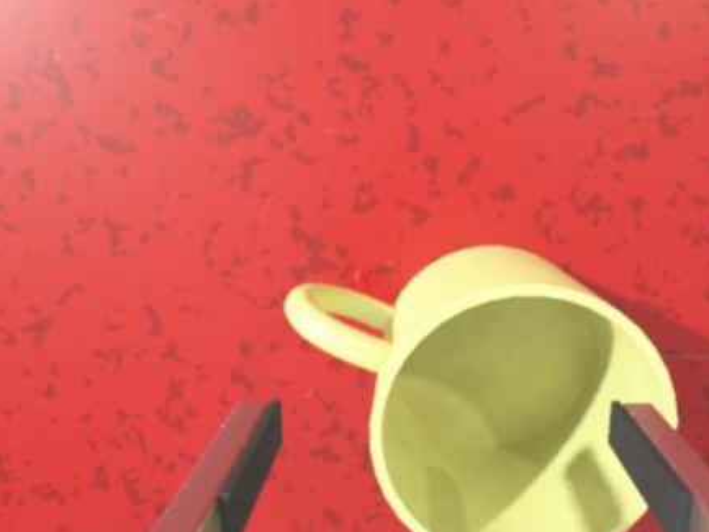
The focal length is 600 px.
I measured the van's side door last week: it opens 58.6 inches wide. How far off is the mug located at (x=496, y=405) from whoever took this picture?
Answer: It's roughly 9.7 inches from the lens.
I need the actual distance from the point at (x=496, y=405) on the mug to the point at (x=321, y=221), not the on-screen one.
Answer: ~4.2 inches
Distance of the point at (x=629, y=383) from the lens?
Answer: The depth is 7.6 inches.
